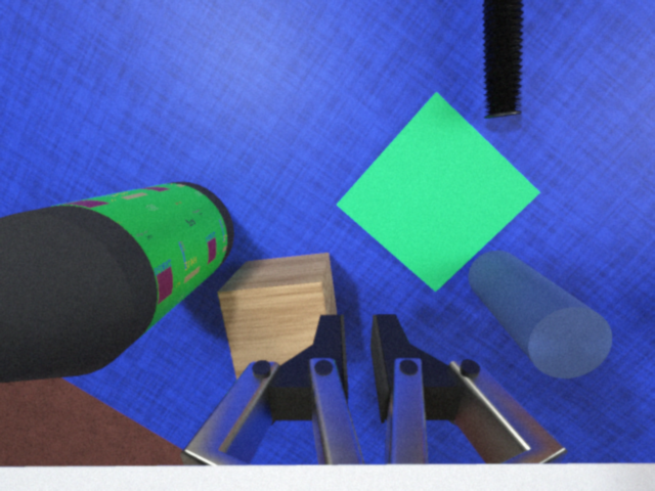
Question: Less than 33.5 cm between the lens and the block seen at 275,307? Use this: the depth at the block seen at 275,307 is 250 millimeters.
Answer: Yes

